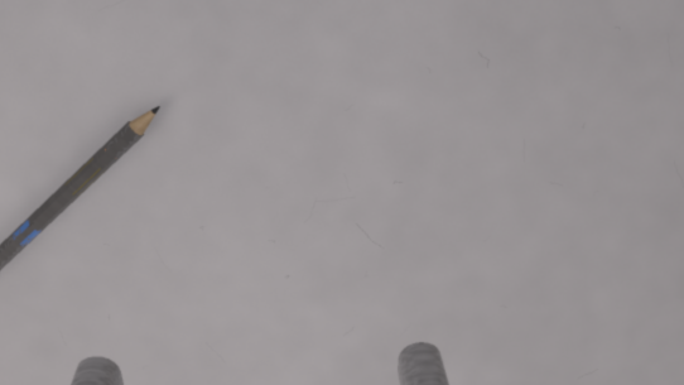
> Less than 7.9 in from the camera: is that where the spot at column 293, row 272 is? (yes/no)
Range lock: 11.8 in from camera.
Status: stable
No.
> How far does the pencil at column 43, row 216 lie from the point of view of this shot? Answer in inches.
10.5 in from the camera.
